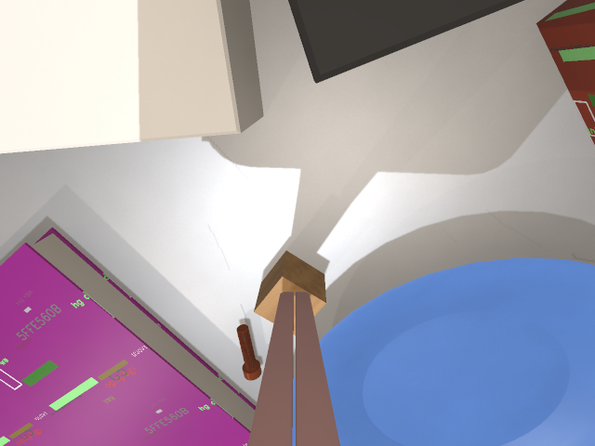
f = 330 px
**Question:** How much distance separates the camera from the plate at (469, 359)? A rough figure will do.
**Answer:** Looks like 16 cm.

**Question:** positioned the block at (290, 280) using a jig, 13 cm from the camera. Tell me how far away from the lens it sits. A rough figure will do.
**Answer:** That's given as 13 cm.

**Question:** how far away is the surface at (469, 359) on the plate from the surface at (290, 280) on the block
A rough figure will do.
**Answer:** 11 cm

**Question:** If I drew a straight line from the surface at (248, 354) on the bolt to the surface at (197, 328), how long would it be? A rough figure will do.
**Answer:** I get 3 cm.

